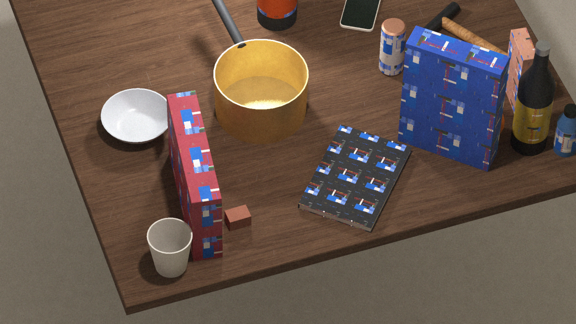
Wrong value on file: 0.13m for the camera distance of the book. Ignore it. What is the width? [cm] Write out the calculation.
Depth ~ 444.1 cm
Edges: (321, 161), (389, 195)
Apparent size = sqrt((389 - 321)**2 + (195 - 161)**2) = 76 px
Focal length ~ 2140 px
Real size = depth * apparent size / focal length = 444.1 * 76 / 2140 = 15.8 cm
